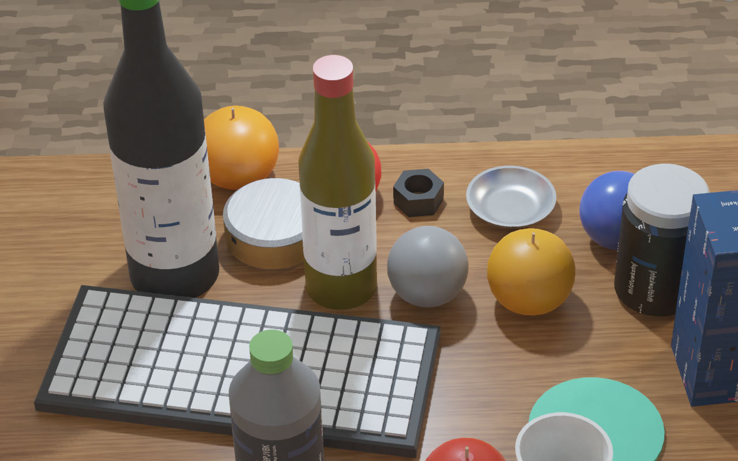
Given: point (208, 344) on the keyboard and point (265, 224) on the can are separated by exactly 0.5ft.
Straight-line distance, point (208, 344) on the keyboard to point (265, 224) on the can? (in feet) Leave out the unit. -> 0.5
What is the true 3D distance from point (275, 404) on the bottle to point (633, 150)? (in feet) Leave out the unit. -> 2
